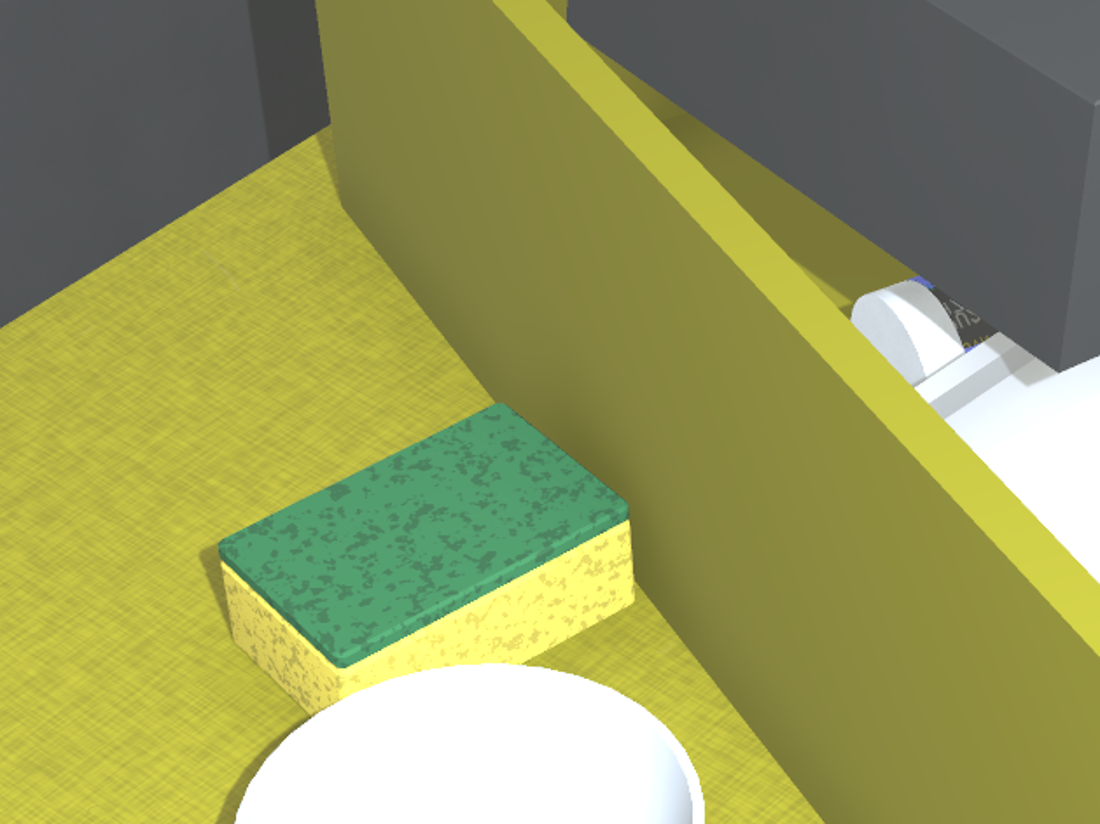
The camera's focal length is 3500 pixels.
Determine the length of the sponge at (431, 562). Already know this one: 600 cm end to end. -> That 600 cm doesn't fit this picture. I'd estimate 11.6 cm.
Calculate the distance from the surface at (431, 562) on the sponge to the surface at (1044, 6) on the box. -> roughly 24.1 cm
